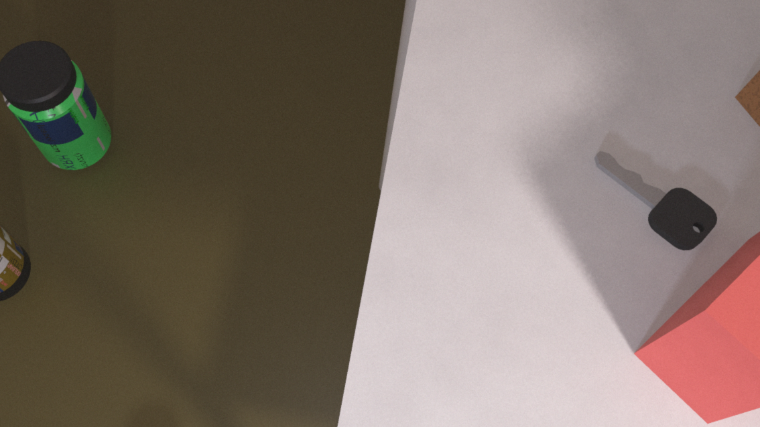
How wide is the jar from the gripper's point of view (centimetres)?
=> 5.9cm
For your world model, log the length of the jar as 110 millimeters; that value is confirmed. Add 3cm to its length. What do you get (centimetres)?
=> 14cm
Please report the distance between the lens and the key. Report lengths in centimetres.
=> 25.9cm
